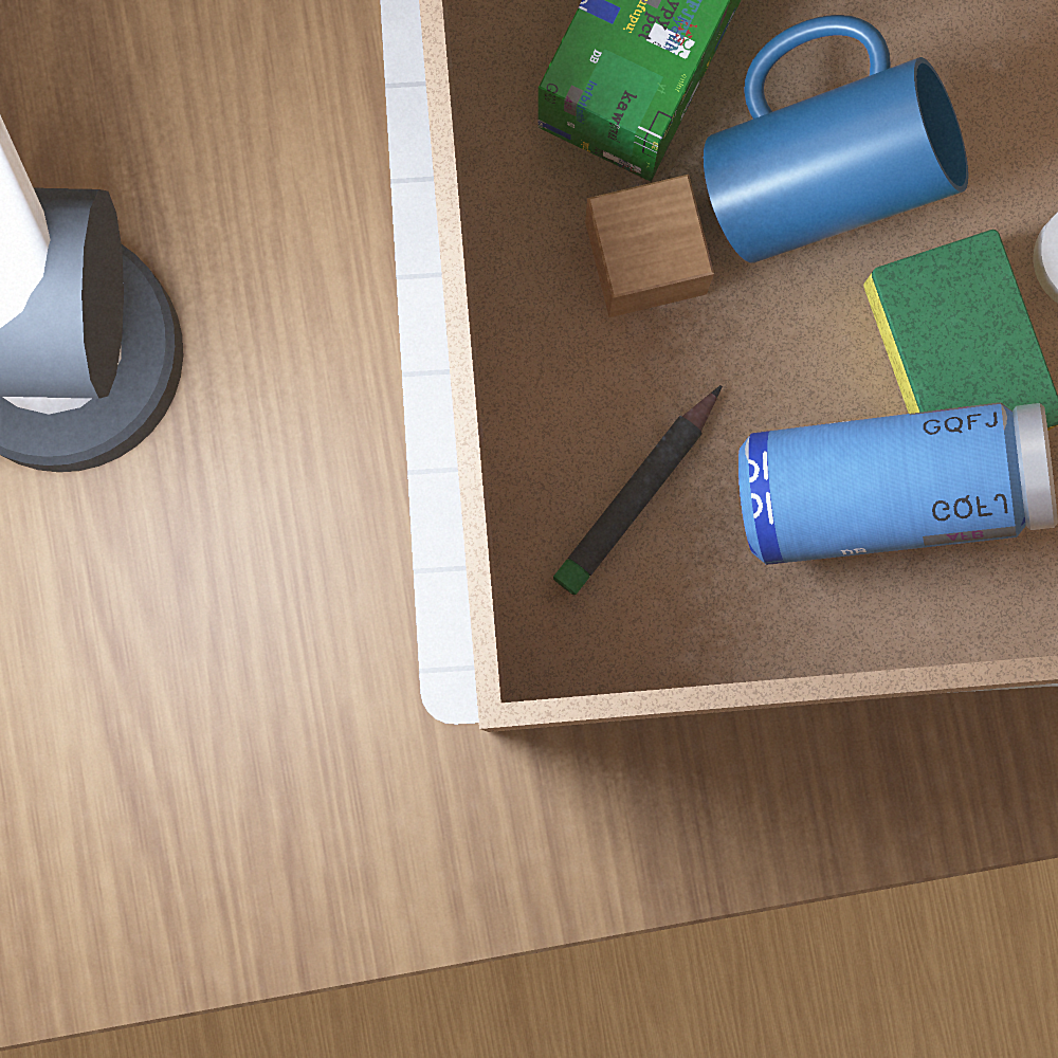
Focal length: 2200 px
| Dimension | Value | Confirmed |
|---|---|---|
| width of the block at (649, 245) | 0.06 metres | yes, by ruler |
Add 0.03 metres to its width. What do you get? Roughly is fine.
It works out to 0.09 metres.

